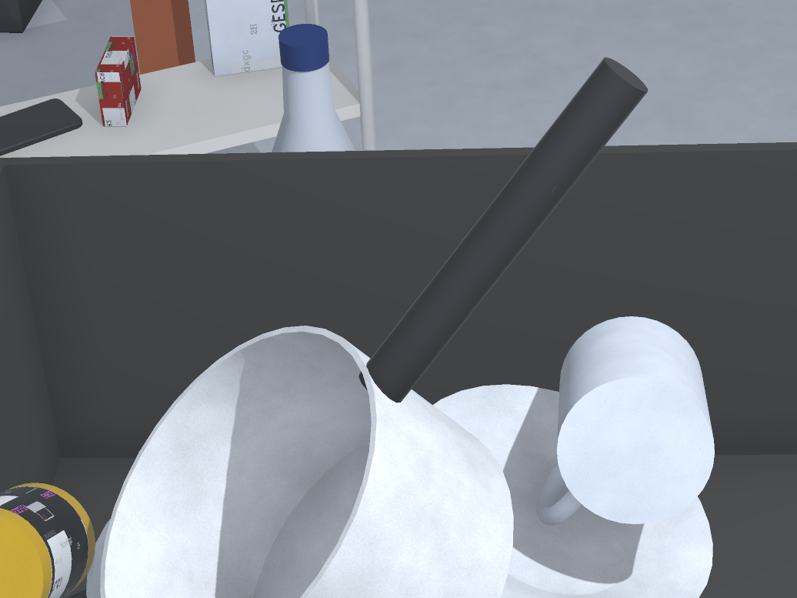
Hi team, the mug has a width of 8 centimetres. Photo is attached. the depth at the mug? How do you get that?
True size = 8.0 cm (your figure)
Endpoints: (558, 414), (713, 442)
Size in pixels = sqrt((713 - 558)^2 + (442 - 414)^2) = 158 px
Focal length ≈ 1950 px
Depth = focal length * true size / size in pixels = 1950 * 8.0 / 158 = 98.7 cm
